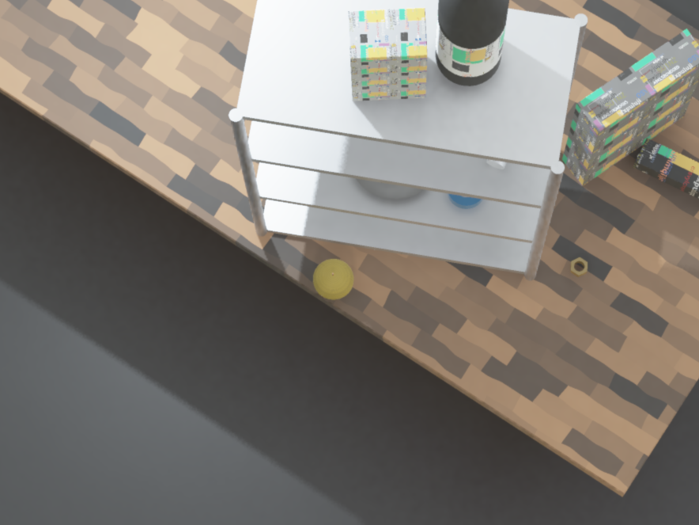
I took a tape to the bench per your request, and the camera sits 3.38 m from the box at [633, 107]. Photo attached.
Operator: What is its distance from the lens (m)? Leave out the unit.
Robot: 3.38
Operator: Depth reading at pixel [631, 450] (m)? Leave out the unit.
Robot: 3.57
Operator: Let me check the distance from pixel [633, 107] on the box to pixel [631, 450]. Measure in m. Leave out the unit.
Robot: 0.54
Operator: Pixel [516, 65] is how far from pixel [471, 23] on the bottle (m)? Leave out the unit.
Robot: 0.25
